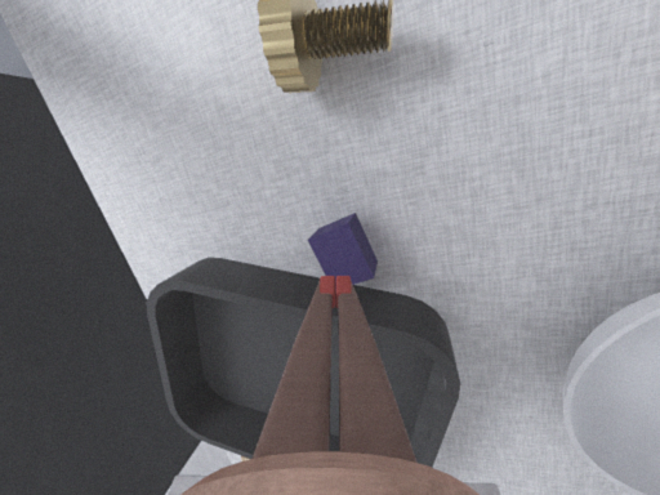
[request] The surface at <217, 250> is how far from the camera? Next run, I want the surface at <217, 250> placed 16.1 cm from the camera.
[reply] 22.5 cm
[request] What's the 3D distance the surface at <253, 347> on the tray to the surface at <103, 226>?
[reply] 46 cm
